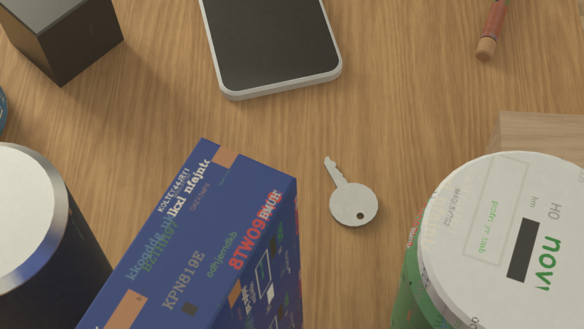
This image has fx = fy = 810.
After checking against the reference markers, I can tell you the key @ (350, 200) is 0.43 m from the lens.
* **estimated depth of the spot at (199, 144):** 0.255 m
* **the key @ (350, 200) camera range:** 0.43 m
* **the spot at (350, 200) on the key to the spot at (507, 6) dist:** 0.161 m
